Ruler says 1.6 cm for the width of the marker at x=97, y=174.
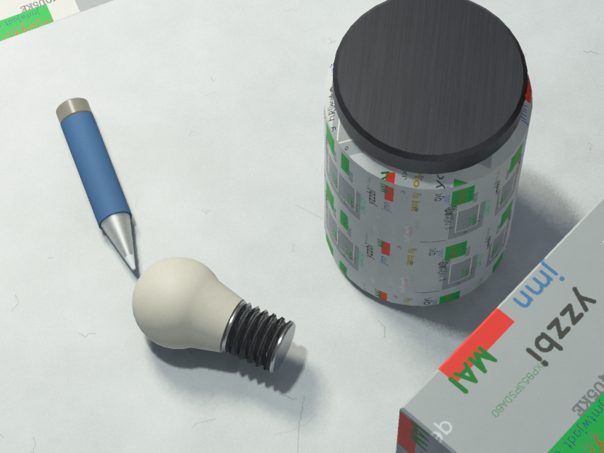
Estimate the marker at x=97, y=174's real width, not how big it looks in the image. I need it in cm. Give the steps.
Actual span = 1.6 cm (from the question)
So the width is 1.6 cm.
